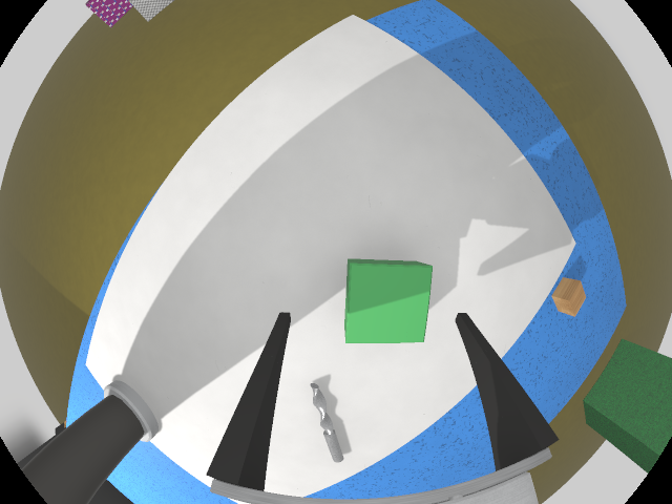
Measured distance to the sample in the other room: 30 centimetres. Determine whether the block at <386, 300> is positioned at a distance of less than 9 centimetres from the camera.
No
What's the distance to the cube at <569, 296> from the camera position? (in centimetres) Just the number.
14.9
